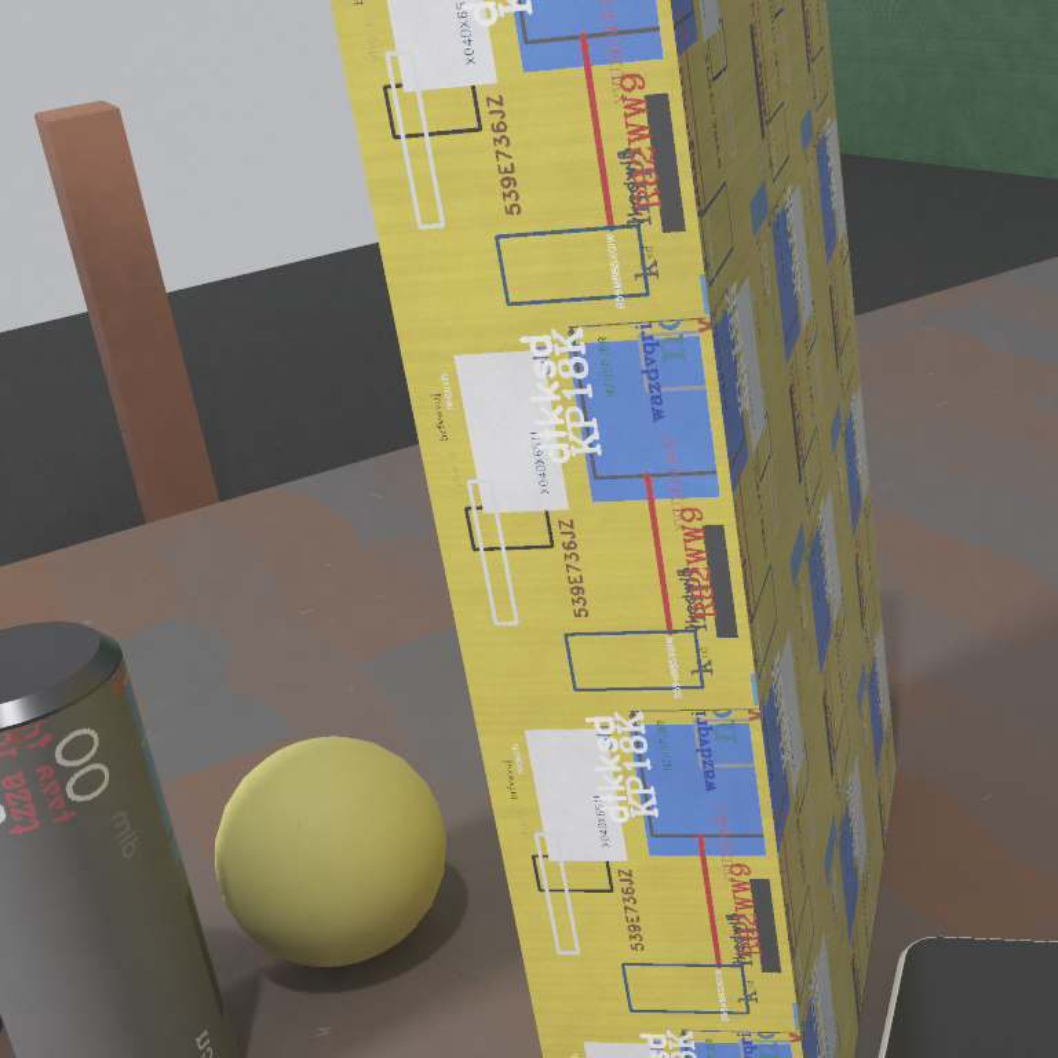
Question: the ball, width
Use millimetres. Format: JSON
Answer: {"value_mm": 64}

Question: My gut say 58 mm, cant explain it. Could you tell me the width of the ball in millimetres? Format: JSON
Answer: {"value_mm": 64}

